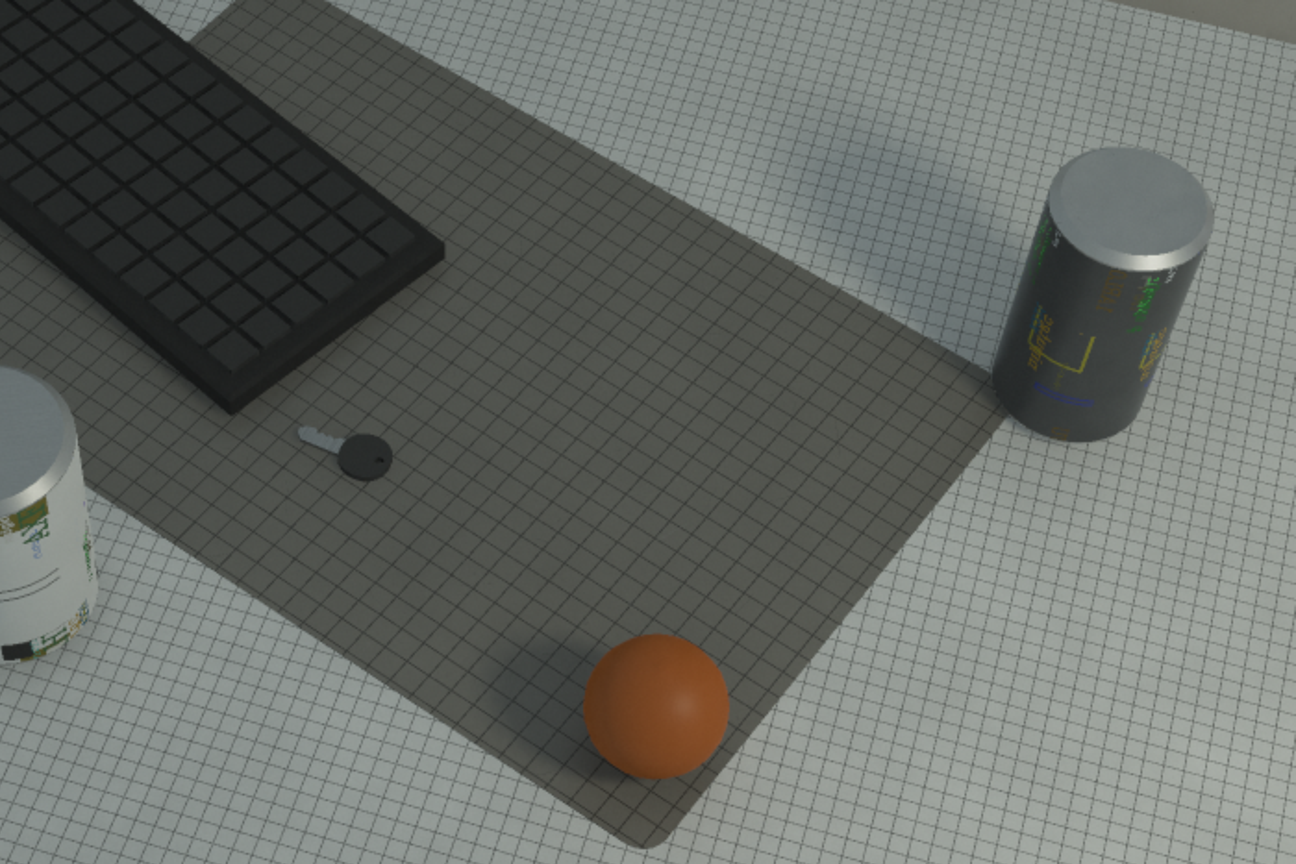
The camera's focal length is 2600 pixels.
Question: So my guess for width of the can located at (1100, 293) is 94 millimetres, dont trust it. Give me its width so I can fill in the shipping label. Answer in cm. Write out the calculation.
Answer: Distance from the camera ≈ 106.1 cm
Edge pixels: (1024, 265), (1174, 324)
Size in the image = √((1174 - 1024)² + (324 - 265)²) = 161 px
Actual size = distance from the camera × size in the image / focal length = 106.1 × 161 / 2600 = 6.6 cm
